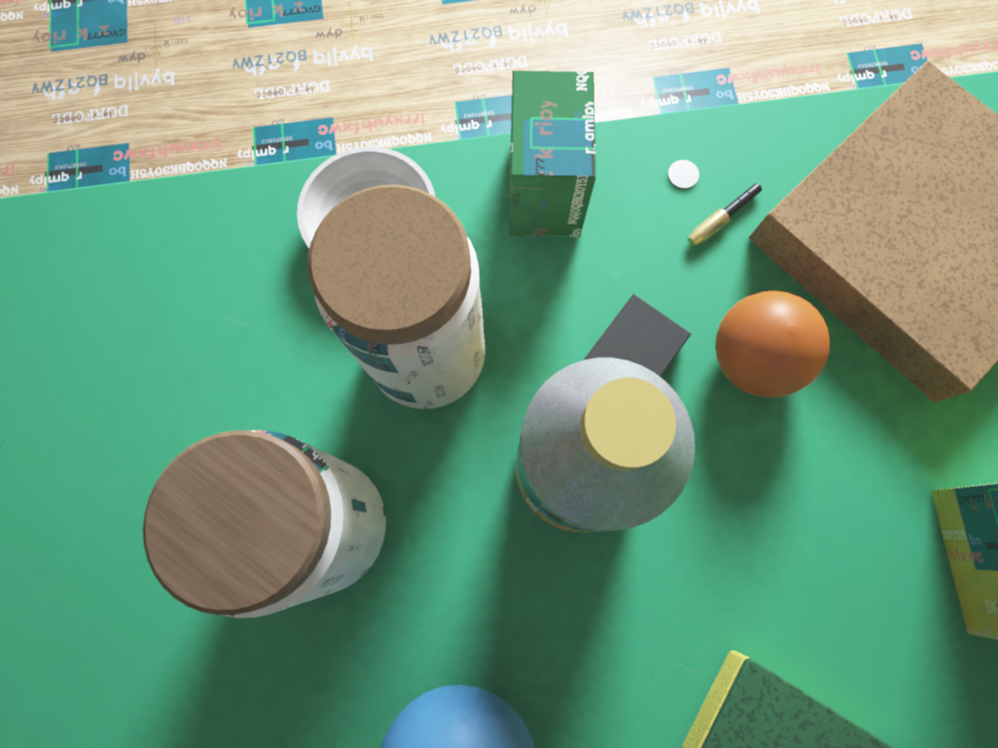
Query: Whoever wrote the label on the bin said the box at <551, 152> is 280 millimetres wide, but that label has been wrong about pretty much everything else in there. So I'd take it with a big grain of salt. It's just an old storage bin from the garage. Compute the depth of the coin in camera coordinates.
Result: 415 millimetres
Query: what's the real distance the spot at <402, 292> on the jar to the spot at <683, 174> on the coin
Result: 240 millimetres
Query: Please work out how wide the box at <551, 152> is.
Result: 42 millimetres
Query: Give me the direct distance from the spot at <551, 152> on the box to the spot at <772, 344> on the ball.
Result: 146 millimetres
